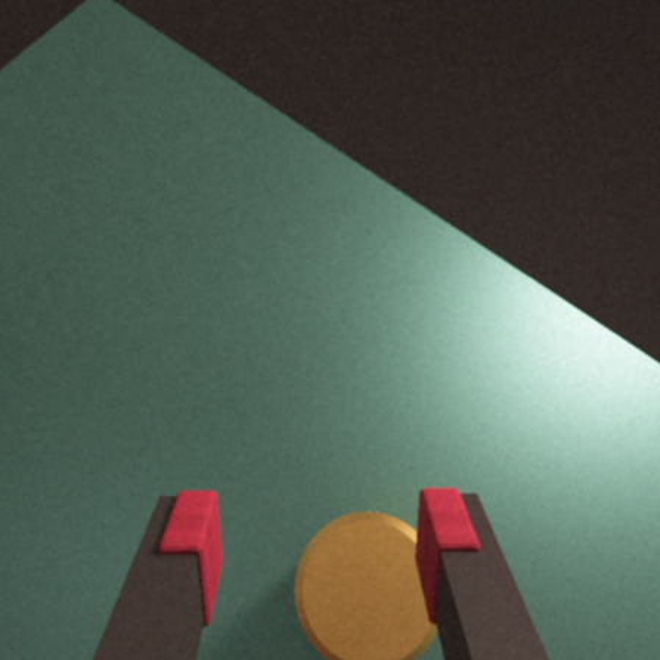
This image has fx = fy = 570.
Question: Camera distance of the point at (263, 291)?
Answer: 0.436 metres

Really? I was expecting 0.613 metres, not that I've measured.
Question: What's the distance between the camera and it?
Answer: 0.436 metres

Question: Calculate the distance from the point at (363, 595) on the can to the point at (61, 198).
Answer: 0.409 metres

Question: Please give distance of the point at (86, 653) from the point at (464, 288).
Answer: 0.355 metres

